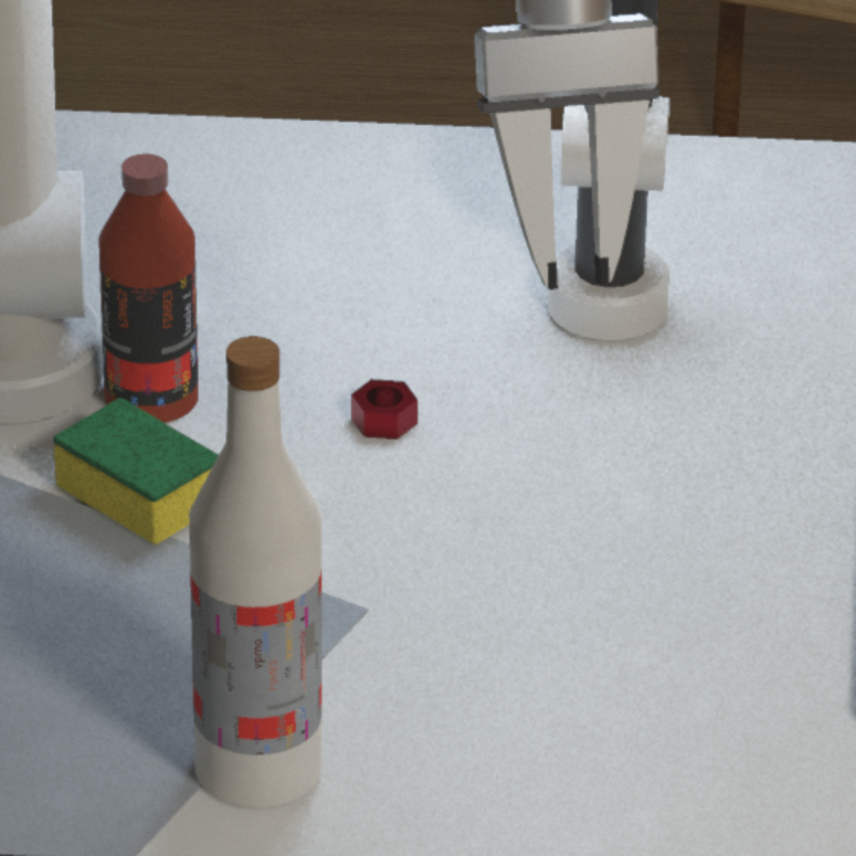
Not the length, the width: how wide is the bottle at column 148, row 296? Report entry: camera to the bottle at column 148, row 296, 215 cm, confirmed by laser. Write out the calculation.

Depth: about 215.0 cm (from the question)
Opposite edges: (101, 289), (196, 287)
Apparent span = sqrt((196 - 101)^2 + (289 - 287)^2) = 95 px
Focal length: about 4510 px
Actual span = depth * apparent span / focal length = 215.0 * 95 / 4510 = 4.5 cm
